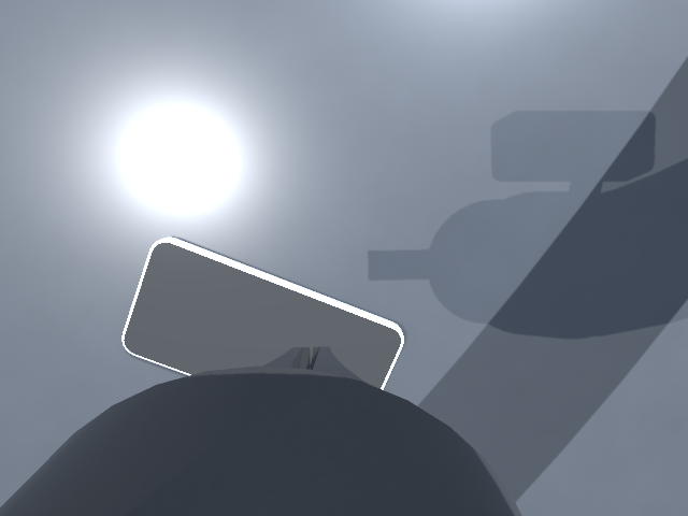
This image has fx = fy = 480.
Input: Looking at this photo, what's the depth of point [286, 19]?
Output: 25.4 cm
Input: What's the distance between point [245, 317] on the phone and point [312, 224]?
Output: 6.7 cm
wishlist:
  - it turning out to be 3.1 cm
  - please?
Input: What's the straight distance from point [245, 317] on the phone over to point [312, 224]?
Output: 6.7 cm
